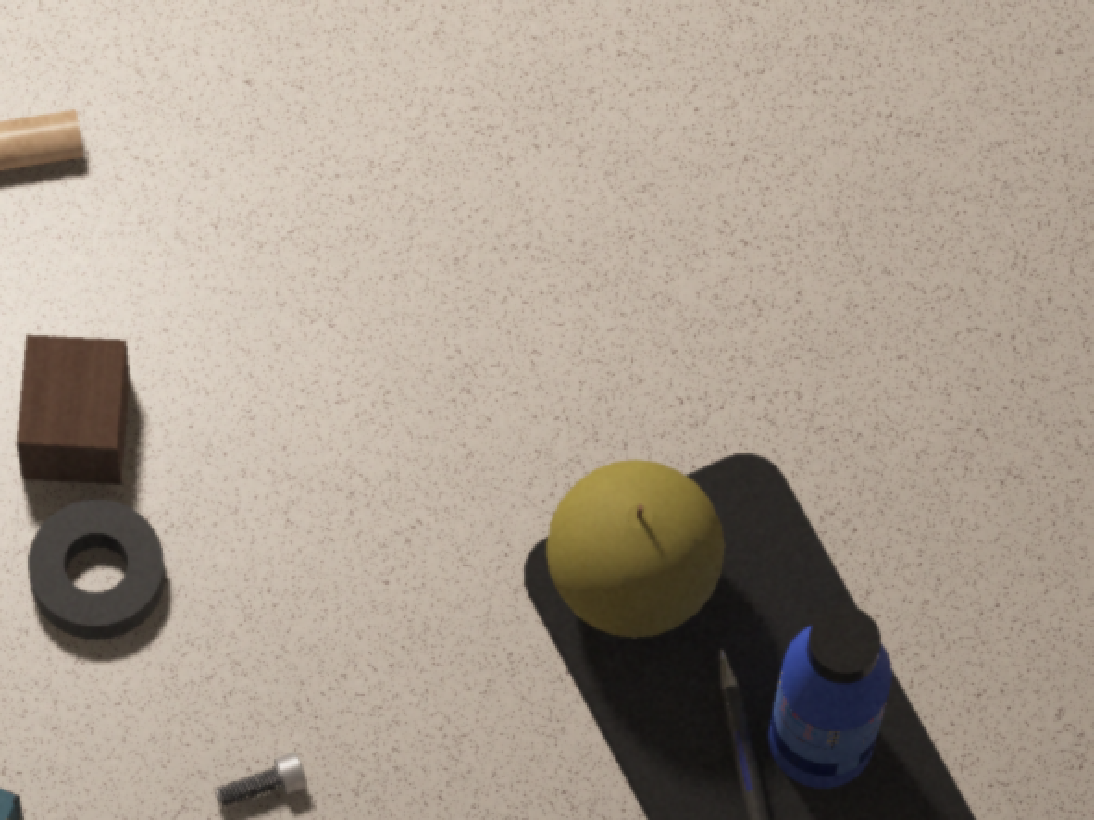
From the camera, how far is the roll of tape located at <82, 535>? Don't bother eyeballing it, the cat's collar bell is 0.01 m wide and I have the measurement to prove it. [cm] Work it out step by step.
True size ≈ 6.7 cm
Edges: (28, 570), (163, 570)
Apparent size = 163 - 28 = 135 px
Focal length ≈ 5070 px
Depth = focal length · true size / apparent size = 5070 · 6.7 / 135 = 251.6 cm
